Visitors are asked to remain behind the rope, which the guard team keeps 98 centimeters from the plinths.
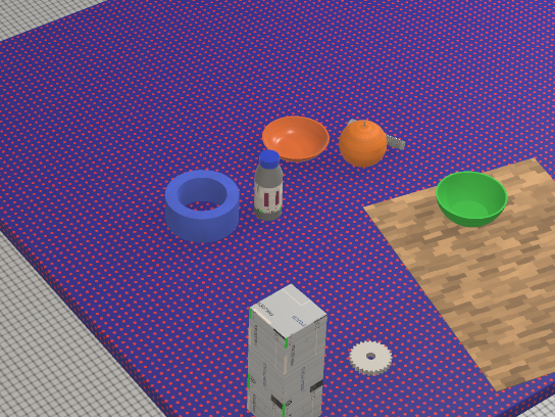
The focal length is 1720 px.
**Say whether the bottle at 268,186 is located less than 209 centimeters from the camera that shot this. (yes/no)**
No.

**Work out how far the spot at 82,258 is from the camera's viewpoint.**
Approx. 256 centimeters.

